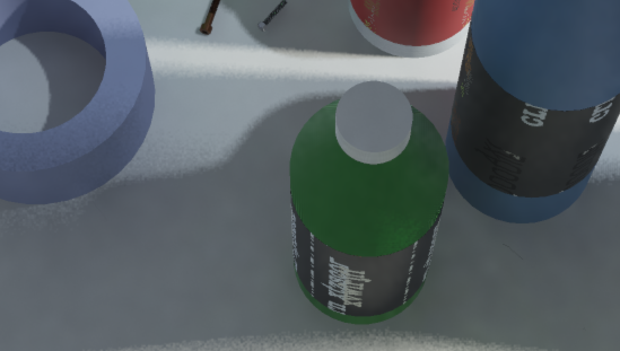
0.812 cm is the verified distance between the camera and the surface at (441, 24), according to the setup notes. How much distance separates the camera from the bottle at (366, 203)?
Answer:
0.659 meters.
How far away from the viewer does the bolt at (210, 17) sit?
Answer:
0.849 meters.
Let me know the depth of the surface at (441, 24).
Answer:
Roughly 0.812 meters. The 0.812 cm figure must have the wrong number or unit.
